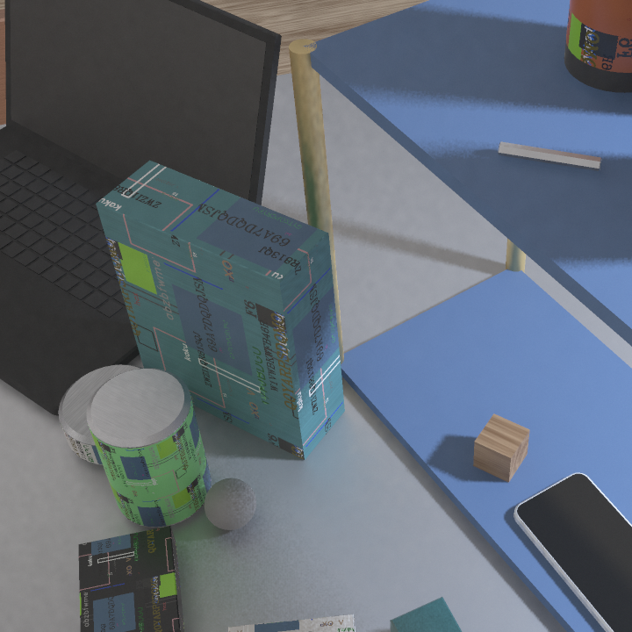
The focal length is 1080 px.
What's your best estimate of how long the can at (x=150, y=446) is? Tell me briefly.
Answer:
Looks like 12.5 centimetres.
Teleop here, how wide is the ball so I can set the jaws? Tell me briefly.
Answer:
Probably around 3.8 centimetres.
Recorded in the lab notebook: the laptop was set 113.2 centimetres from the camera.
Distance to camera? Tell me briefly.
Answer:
That's 113.2 centimetres.
